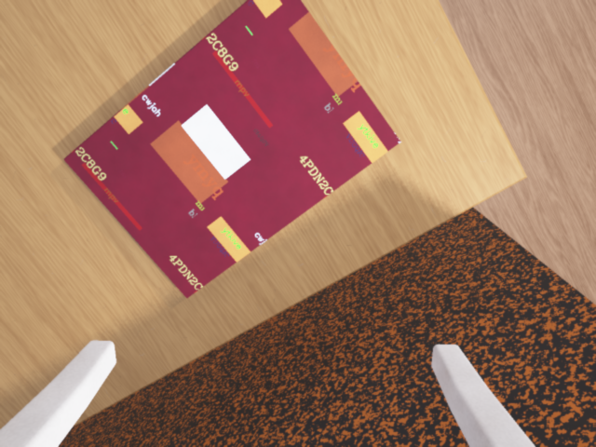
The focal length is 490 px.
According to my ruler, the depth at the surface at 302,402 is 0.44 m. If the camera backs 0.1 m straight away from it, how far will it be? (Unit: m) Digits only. 0.54
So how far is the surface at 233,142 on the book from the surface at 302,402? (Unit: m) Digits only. 0.261
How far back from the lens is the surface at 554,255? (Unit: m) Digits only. 0.937
